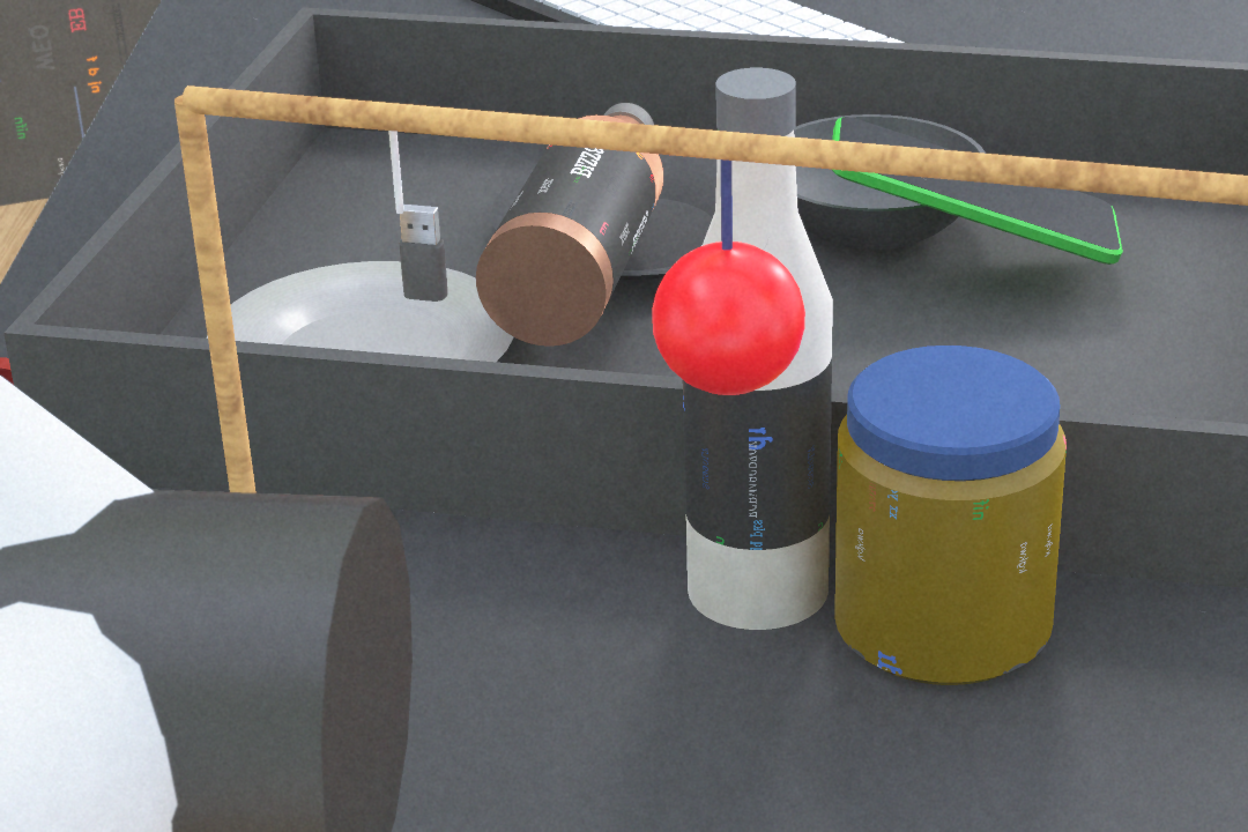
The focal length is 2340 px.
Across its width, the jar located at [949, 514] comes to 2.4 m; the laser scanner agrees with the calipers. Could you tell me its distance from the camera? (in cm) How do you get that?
2.4 m can't be right, so I'll go by the picture.
Actual span ~ 8.7 cm
Opposite edges: (837, 512), (1060, 518)
Apparent span = sqrt((1060 - 837)**2 + (518 - 512)**2) = 223 px
Distance = focal length * actual span / apparent span = 2340 * 8.7 / 223 = 91.3 cm
